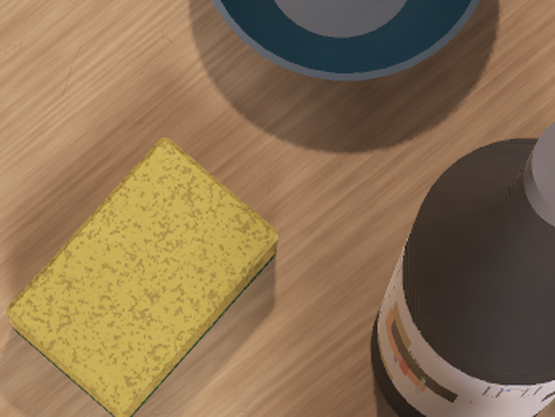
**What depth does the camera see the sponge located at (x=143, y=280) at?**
931 millimetres

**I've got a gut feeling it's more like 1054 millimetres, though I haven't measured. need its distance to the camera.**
931 millimetres

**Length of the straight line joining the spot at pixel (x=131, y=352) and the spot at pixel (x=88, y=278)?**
33 millimetres

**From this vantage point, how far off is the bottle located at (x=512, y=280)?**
739 millimetres

